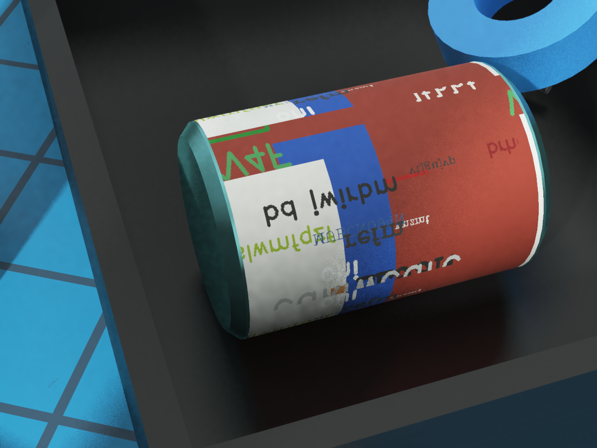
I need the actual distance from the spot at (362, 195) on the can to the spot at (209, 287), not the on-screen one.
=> 7.3cm
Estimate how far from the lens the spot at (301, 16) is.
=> 49.3cm
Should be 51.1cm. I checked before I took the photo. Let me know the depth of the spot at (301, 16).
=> 51.1cm
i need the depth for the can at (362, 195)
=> 32.5cm
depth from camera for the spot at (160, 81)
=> 47.4cm
